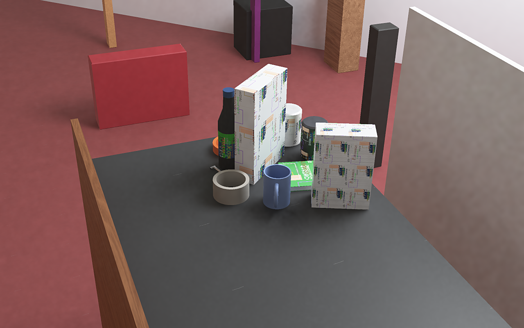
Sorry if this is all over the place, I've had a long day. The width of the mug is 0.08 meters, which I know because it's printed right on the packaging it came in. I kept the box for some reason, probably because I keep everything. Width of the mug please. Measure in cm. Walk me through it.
Real size = 8.0 cm (as stated)
Answer: 8.0 cm
